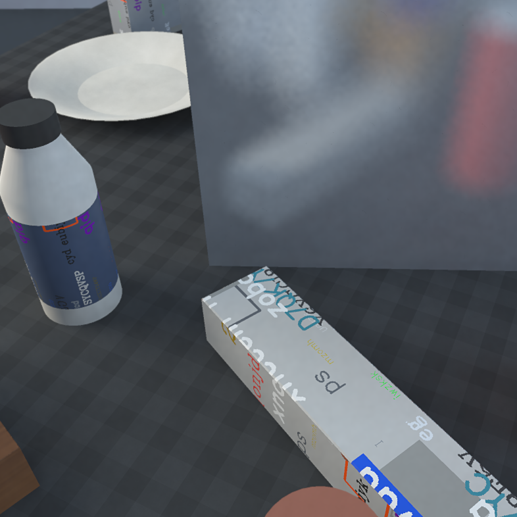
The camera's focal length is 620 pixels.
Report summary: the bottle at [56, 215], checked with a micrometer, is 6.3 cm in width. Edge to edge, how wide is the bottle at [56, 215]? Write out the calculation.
True span ≈ 6.3 cm (given)
Answer: 6.3 cm
